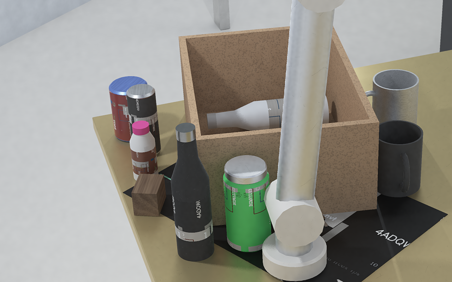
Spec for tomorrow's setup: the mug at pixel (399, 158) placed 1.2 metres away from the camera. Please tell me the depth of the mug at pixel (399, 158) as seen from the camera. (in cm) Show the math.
Actual size ≈ 7.4 cm
Endpoints: (378, 158), (421, 159)
Size in the image = √((421 - 378)² + (159 - 158)²) = 43 px
Focal length ≈ 1000 px
Depth = focal length · actual size / size in the image = 1000 · 7.4 / 43 = 172.1 cm
